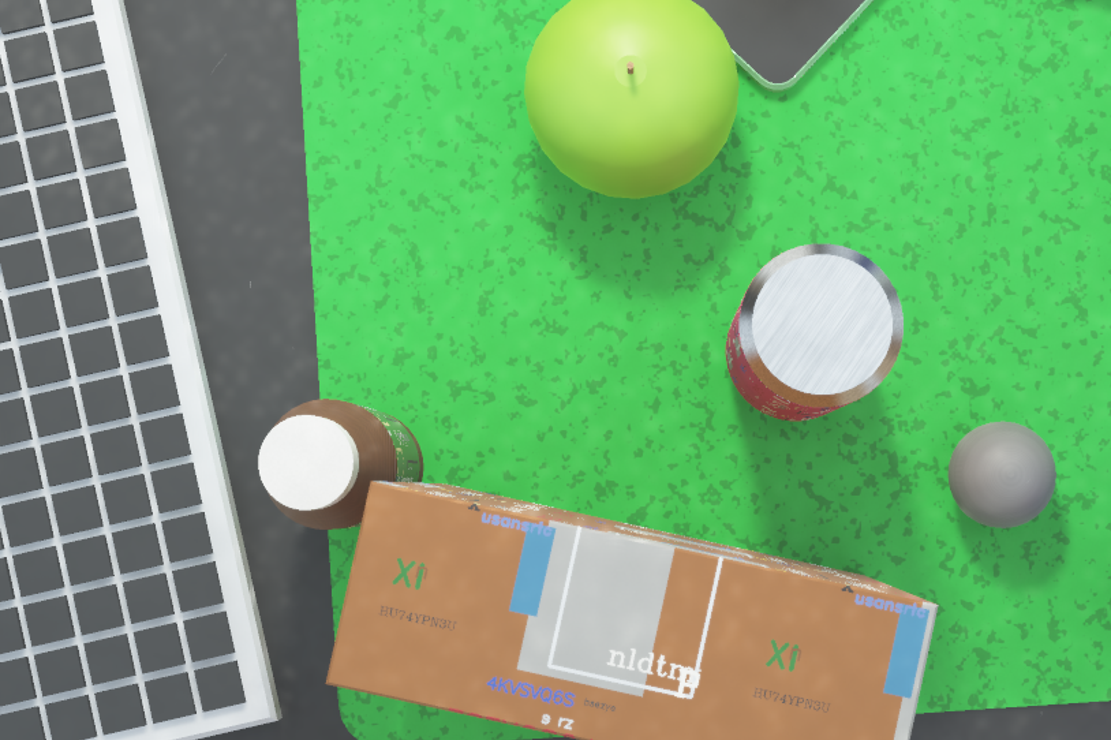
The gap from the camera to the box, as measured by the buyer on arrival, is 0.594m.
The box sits 0.594m from the camera.
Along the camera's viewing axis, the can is 0.676m out.
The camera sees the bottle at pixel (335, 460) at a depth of 0.668m.
